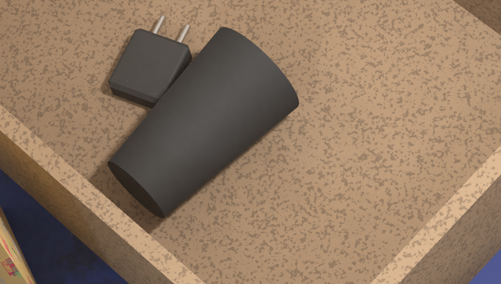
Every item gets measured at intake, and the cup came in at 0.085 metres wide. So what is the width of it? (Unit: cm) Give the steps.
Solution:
Actual span = 8.5 cm (your figure)
So the width is 8.5 cm.
